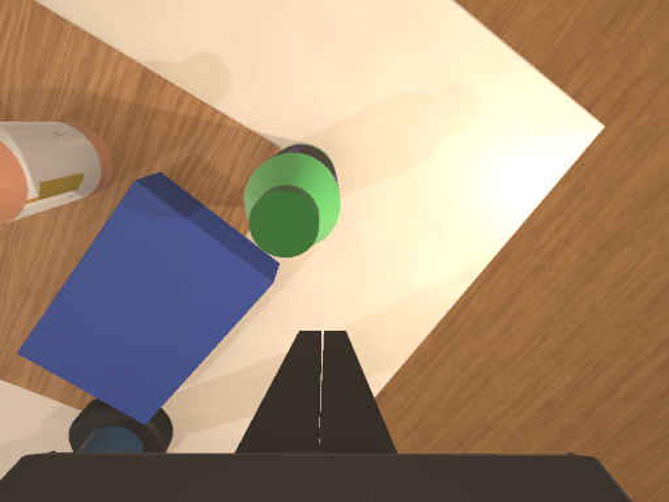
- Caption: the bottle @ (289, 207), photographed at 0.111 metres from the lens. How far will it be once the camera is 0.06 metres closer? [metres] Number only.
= 0.051
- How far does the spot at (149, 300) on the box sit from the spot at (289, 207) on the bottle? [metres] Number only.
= 0.129
